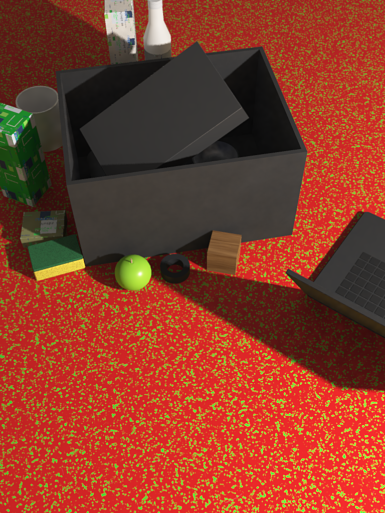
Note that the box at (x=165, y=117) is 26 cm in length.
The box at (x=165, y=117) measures 16 cm across.
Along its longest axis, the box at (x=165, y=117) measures 26 cm.
